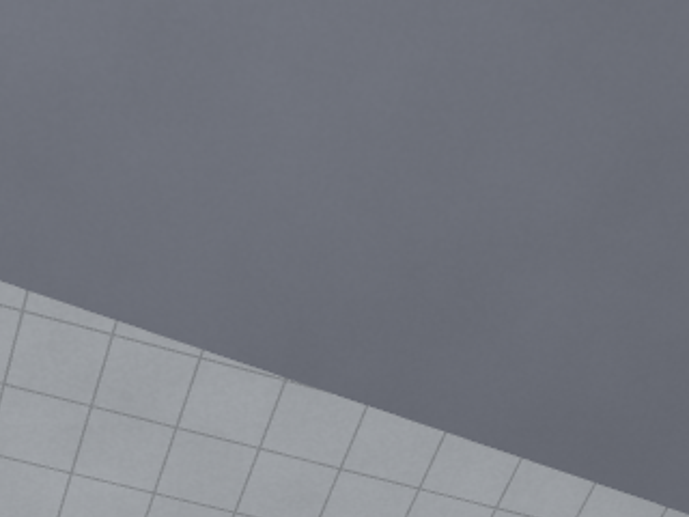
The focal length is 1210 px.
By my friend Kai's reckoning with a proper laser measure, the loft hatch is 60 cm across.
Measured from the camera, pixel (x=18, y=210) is 15.5 cm away.
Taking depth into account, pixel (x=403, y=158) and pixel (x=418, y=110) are 0.7 cm apart.
